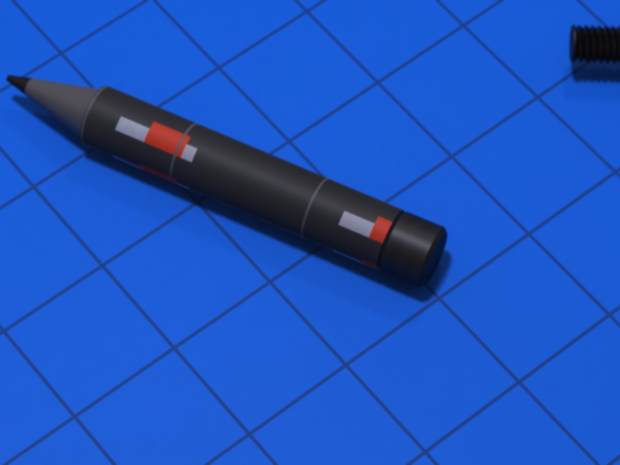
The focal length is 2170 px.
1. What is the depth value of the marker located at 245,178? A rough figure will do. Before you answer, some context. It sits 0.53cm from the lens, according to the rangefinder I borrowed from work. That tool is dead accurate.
Roughly 52cm. The 0.53cm figure must have the wrong number or unit.
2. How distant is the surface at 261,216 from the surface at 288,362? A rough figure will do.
Close to 4cm.
